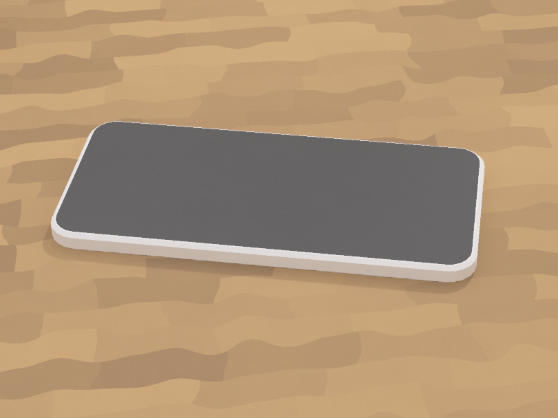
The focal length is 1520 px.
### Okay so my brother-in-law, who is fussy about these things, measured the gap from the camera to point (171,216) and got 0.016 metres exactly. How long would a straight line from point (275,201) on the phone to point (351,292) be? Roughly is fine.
About 0.05 metres, straight-line.

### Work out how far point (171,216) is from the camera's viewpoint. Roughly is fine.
0.016 metres can't be right. It looks like about 0.57 metres.

